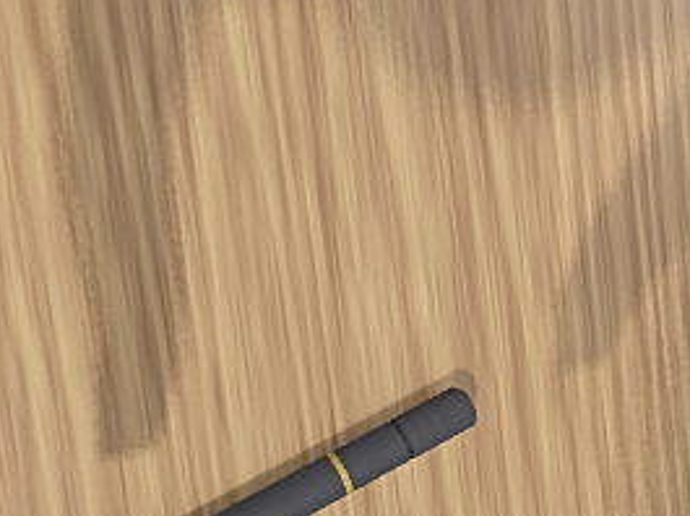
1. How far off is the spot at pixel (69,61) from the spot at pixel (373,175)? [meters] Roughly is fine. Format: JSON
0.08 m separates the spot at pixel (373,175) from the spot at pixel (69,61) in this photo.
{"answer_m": 0.08}
